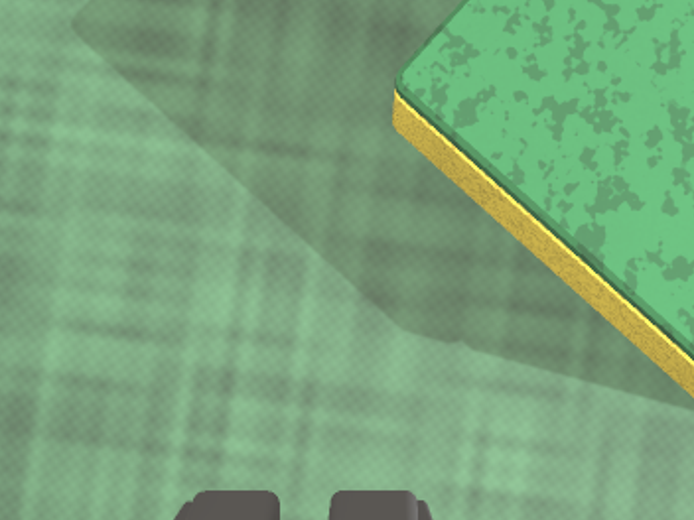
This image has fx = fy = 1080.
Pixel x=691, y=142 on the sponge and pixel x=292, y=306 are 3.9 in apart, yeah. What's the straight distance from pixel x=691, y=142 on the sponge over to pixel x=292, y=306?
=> 3.9 in
